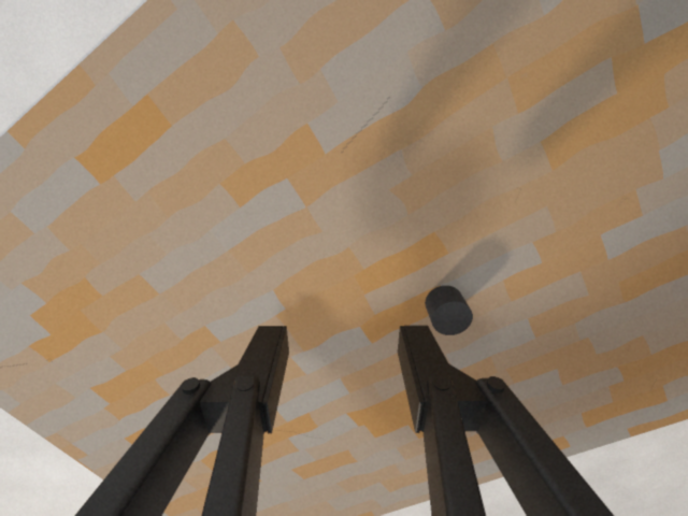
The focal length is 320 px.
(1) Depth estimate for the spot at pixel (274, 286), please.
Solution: 15.5 centimetres
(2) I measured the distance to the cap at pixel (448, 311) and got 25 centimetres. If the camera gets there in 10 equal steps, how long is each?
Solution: 2.5 centimetres
